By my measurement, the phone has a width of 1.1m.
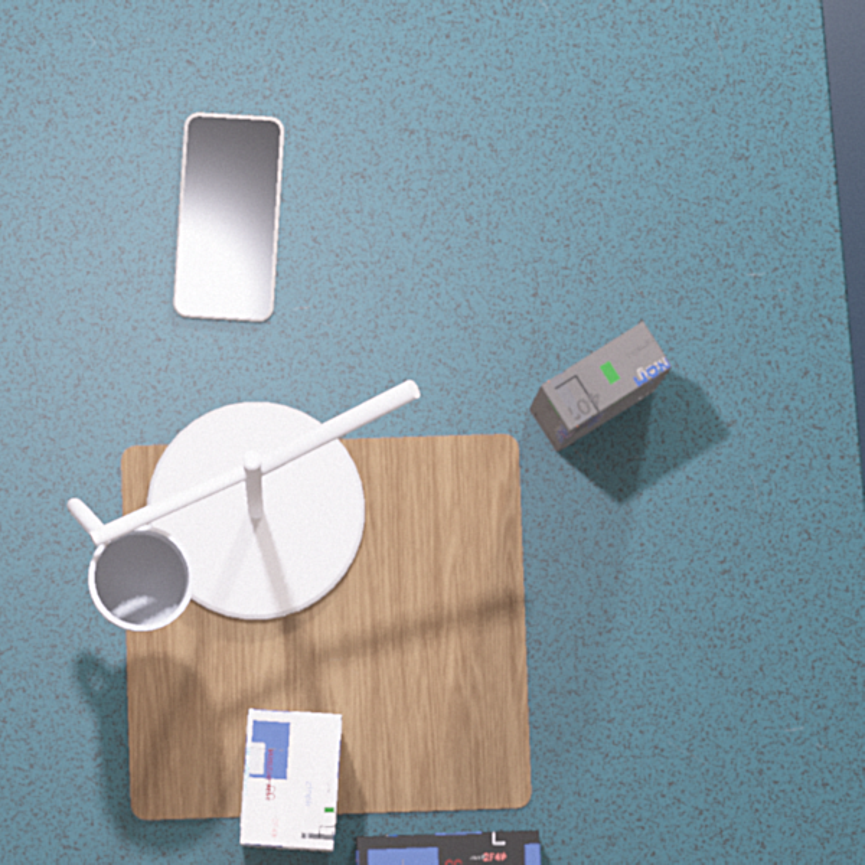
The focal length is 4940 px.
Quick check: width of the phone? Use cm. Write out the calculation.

1.1m can't be right, so I'll go by the picture.
Depth: about 366.0 cm
Edge pixels: (179, 214), (277, 220)
Span in pixels = sqrt((277 - 179)^2 + (220 - 214)^2) = 98 px
Actual span = depth * span in pixels / focal length = 366.0 * 98 / 4940 = 7.3 cm
